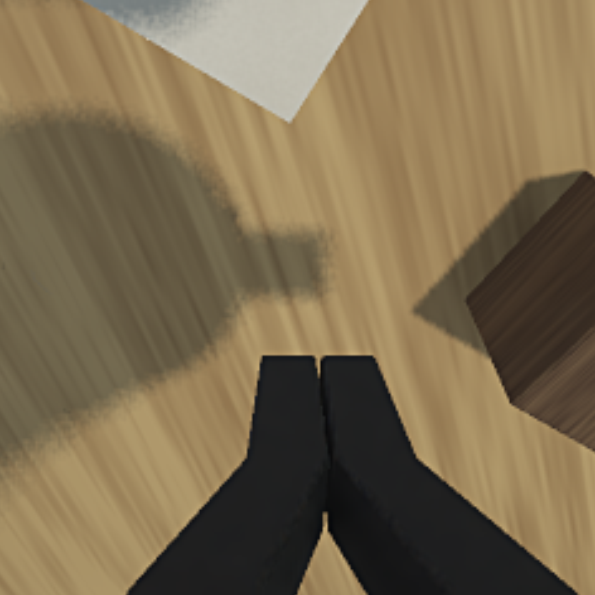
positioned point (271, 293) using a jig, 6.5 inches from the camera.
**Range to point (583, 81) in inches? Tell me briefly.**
The camera is 5.5 inches from point (583, 81).

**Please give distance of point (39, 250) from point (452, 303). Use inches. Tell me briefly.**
It comes to 3.8 inches.

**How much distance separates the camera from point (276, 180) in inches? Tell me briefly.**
Depth: 5.9 inches.

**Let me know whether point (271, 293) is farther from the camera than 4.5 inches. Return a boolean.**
True

